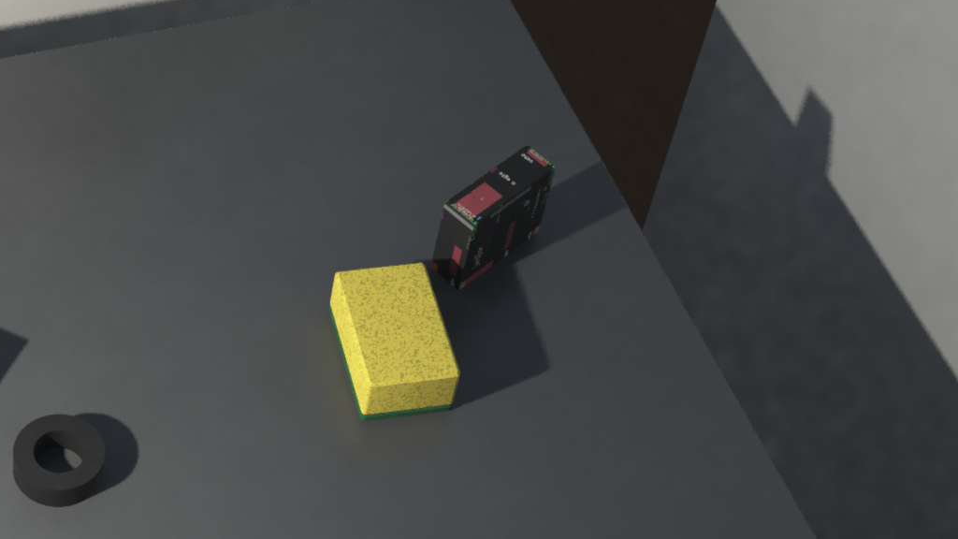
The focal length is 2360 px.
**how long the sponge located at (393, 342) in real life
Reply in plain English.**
Roughly 0.1 m at its longest.

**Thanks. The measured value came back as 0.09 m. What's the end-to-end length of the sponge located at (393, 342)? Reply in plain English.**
0.09 m, going by the figure you gave.

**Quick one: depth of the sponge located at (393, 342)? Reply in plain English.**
1.35 m from the camera.

